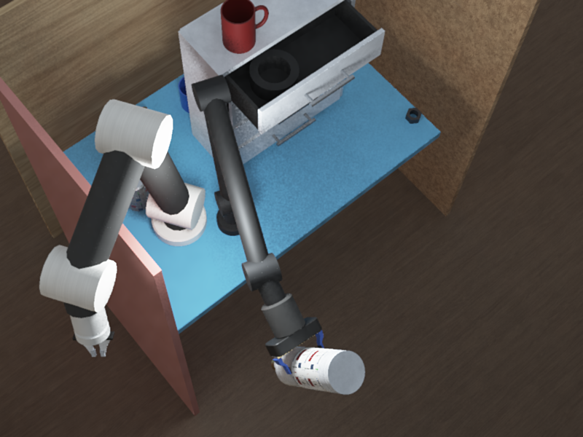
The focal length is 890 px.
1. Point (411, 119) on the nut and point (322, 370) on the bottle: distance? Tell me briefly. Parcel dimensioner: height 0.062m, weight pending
It's about 0.92m.
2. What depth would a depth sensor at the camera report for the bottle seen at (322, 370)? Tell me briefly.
Estimated at 1.79m.
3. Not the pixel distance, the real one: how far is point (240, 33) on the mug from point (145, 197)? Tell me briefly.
Approximately 0.56m.
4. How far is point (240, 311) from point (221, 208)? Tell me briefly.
~0.95m
